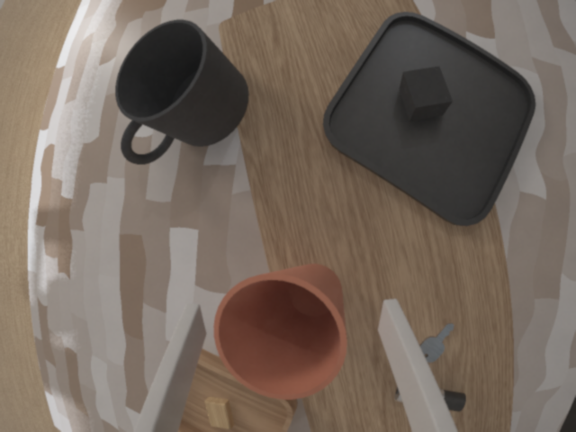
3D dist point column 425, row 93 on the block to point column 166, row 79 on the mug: 0.238 metres
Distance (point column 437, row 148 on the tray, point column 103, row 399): 0.508 metres
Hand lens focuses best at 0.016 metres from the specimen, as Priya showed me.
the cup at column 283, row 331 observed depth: 0.205 metres
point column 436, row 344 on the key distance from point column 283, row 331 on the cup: 0.132 metres
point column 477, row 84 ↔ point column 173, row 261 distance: 0.335 metres
